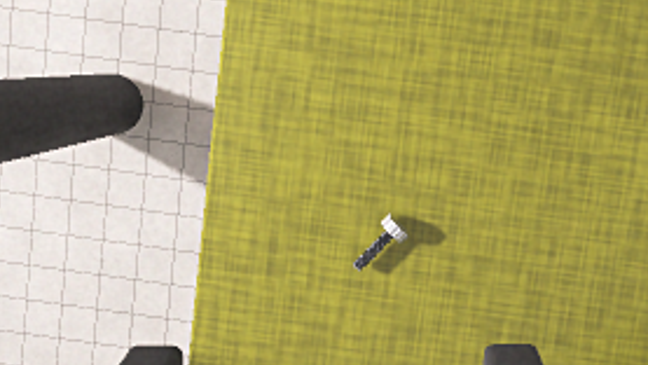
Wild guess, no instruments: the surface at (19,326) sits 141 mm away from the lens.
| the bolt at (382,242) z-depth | 427 mm |
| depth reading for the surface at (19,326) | 1436 mm |
